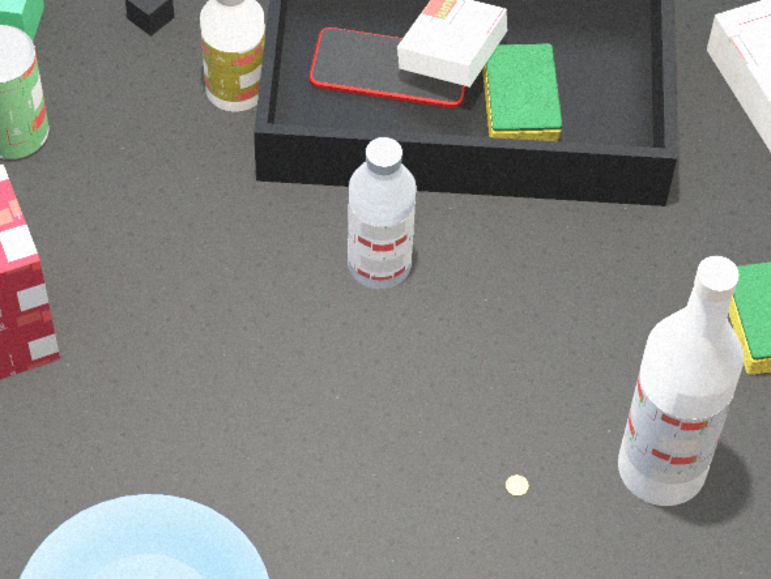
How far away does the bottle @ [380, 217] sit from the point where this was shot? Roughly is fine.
175cm.
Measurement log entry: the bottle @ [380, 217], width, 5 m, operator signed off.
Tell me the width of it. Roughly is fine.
5 m can't be right. It looks like about 5cm.
